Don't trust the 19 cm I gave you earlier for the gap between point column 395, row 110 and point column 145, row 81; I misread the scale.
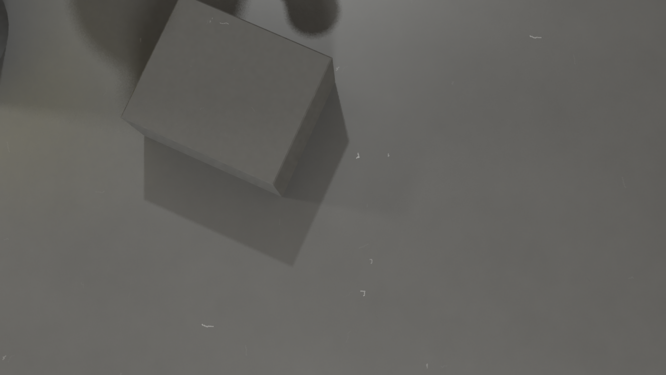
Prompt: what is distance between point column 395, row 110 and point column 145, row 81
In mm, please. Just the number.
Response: 158

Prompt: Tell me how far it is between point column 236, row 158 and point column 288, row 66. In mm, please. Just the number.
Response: 62

